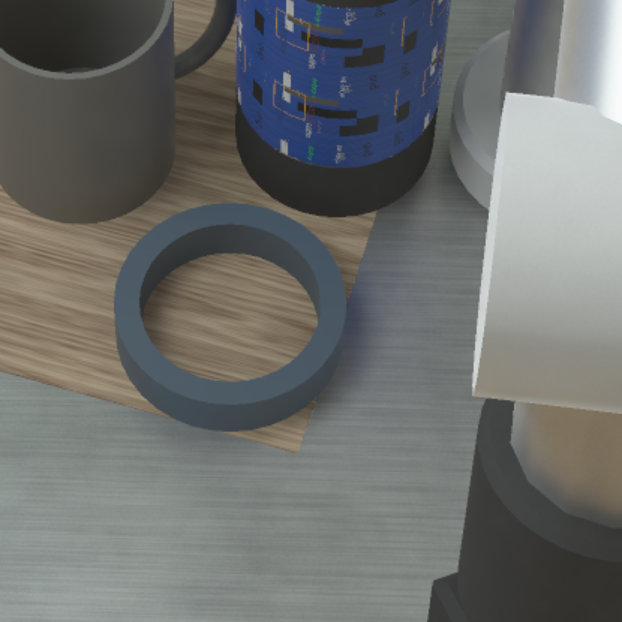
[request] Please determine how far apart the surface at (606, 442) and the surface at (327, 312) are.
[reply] About 51.1 cm
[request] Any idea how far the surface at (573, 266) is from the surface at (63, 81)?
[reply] About 53.6 cm
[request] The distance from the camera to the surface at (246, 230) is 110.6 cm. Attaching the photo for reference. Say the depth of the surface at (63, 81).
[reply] About 104 cm
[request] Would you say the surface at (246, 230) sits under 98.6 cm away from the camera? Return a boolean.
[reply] False
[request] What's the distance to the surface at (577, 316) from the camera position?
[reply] About 57.9 cm
